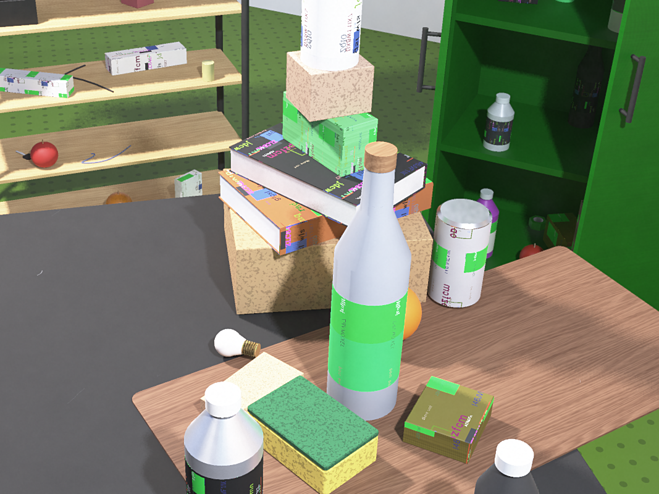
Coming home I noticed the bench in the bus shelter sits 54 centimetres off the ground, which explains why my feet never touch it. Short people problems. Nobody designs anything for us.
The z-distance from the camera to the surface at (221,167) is 273.9 centimetres.
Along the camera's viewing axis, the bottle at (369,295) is 96.9 centimetres out.
